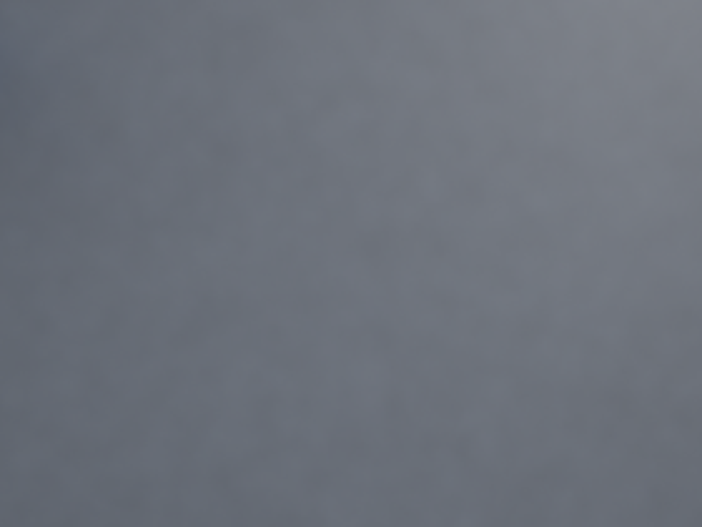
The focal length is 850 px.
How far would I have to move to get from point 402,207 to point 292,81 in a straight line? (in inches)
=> 2
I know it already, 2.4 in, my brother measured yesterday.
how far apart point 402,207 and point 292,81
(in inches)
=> 2.4
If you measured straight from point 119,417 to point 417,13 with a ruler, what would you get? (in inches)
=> 6.6
